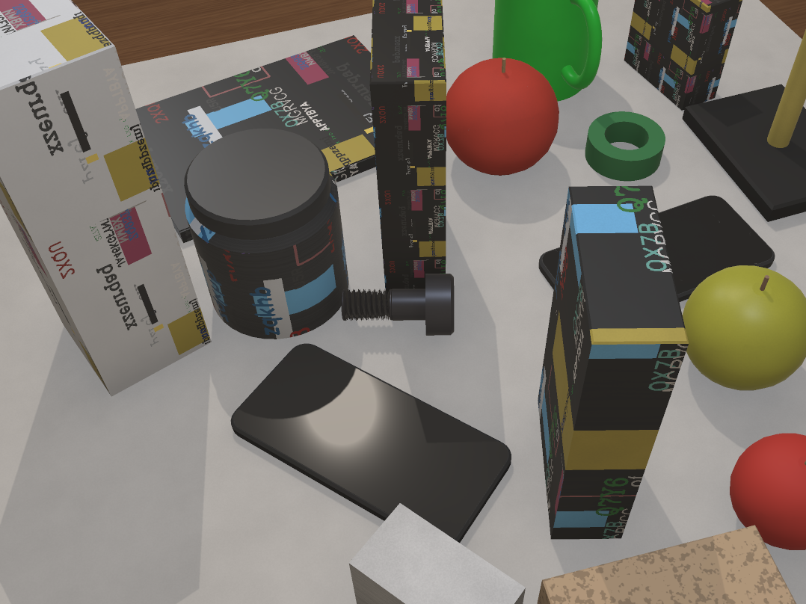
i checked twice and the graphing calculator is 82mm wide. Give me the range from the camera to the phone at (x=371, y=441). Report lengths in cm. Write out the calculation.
Physical span: about 15.1 cm
Opposite edges: (258, 385), (485, 503)
Span in pixels = sqrt((485 - 258)^2 + (503 - 385)^2) = 256 px
Focal length: about 900 px
Depth = focal length * physical span / span in pixels = 900 * 15.1 / 256 = 53.1 cm
